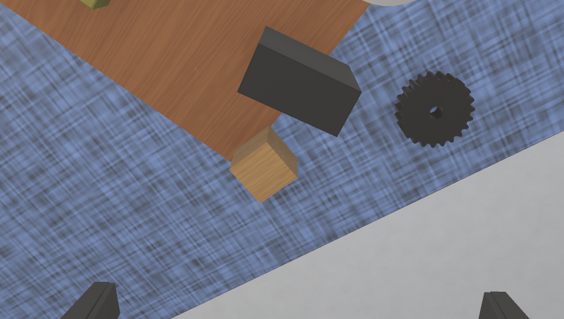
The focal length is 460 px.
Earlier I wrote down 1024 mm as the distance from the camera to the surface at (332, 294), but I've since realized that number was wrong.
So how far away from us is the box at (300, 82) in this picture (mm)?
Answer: 263 mm
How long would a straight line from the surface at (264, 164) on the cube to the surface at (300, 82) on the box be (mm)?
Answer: 83 mm
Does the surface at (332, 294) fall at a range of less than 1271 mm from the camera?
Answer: no
